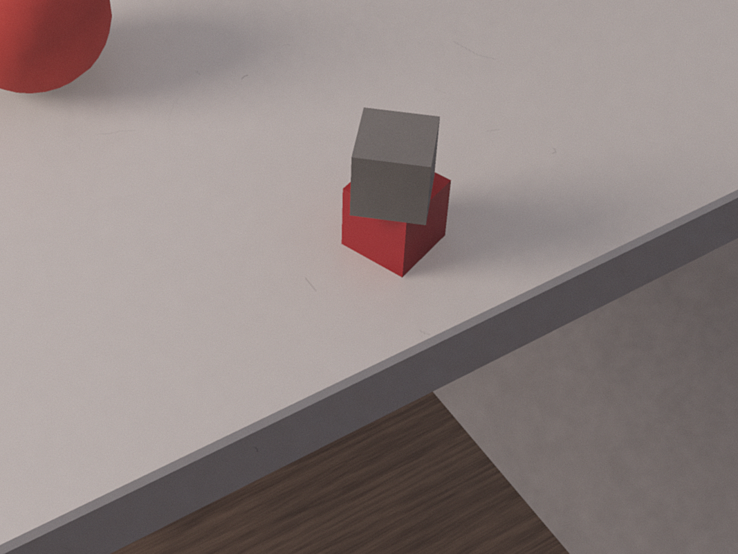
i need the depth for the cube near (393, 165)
approximately 0.387m

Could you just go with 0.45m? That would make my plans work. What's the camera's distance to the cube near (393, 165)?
approximately 0.387m

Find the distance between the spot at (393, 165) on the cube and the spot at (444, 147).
approximately 0.088m

